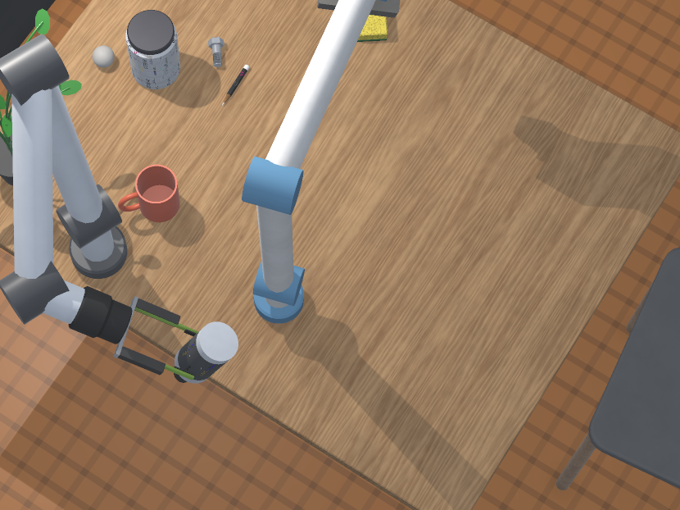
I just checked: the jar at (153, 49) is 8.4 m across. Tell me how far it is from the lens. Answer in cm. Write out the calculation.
8.4 m can't be right, so I'll go by the picture.
Physical span ~ 8.6 cm
Opposite edges: (129, 52), (178, 46)
Apparent span = sqrt((178 - 129)**2 + (52 - 46)**2) = 49 px
Focal length ~ 1800 px
Depth = focal length * physical span / apparent span = 1800 * 8.6 / 49 = 315.9 cm
